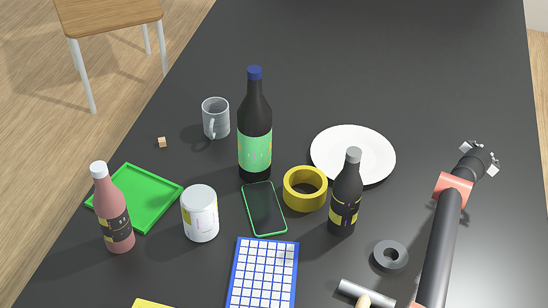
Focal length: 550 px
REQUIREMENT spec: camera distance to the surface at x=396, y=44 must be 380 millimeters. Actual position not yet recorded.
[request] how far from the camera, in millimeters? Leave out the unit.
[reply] 1690
